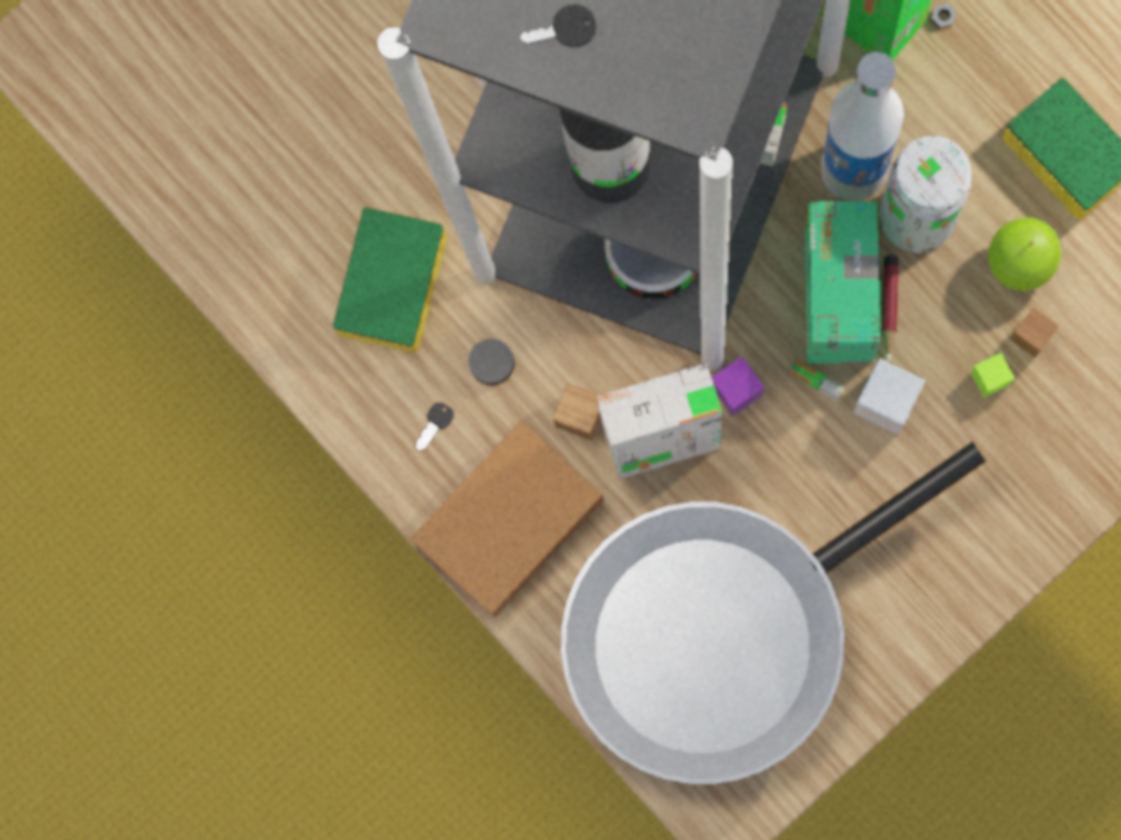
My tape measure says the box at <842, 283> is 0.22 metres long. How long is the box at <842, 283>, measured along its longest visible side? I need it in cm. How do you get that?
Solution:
Actual span = 22.0 cm (your figure)
Answer: 22.0 cm
